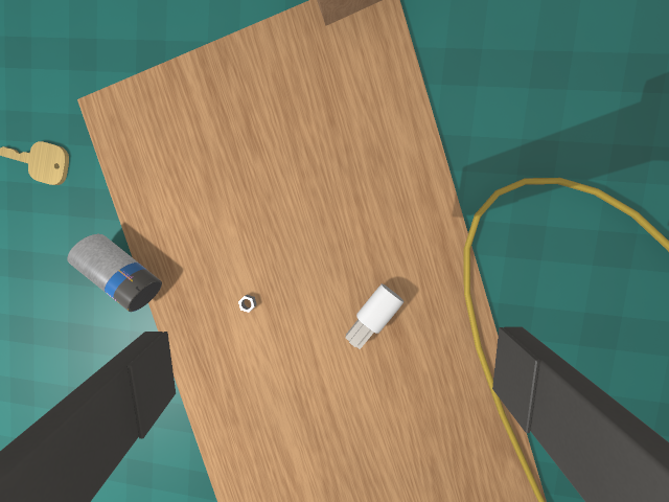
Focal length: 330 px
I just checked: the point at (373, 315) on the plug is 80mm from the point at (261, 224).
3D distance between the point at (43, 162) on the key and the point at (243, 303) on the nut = 149mm.
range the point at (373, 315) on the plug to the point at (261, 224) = 80mm.
